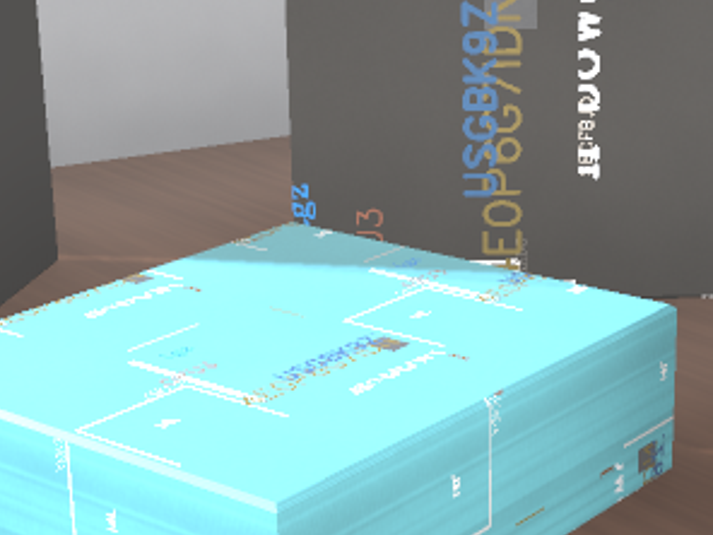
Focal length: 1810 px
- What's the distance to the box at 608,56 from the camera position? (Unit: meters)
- 0.332 m
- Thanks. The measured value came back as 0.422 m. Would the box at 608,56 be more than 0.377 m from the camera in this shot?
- yes
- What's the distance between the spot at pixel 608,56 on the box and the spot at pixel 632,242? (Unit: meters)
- 0.046 m
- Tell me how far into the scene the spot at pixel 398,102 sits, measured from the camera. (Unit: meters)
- 0.427 m
